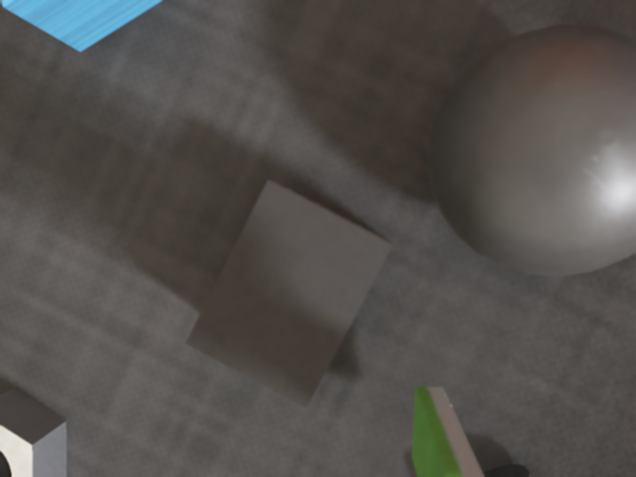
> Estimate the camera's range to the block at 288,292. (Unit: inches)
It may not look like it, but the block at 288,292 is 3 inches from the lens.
3 inches
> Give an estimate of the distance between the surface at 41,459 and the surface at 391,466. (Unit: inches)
2.3 inches
